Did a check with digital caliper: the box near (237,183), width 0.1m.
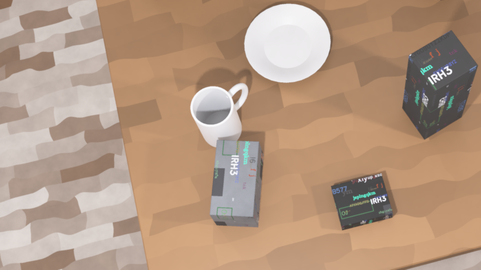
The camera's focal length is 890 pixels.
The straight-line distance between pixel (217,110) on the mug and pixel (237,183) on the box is 0.22m.
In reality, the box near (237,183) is 0.1m wide.
